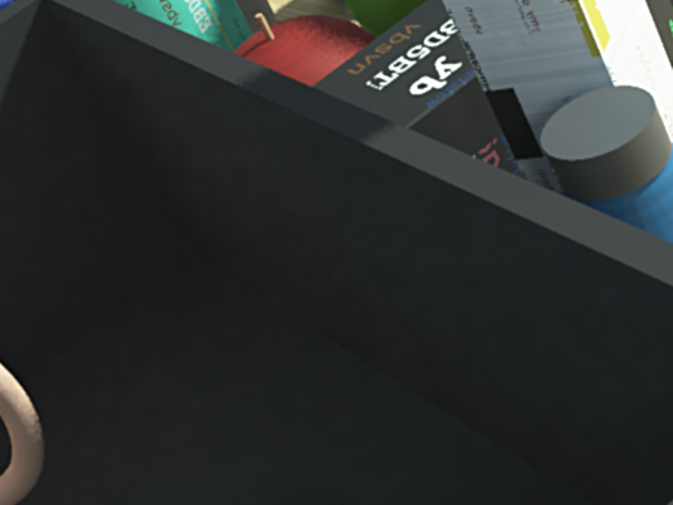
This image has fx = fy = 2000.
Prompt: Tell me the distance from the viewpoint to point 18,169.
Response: It's about 699 millimeters away.

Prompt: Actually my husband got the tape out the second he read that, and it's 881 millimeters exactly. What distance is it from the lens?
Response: The stated value is 881 millimeters.

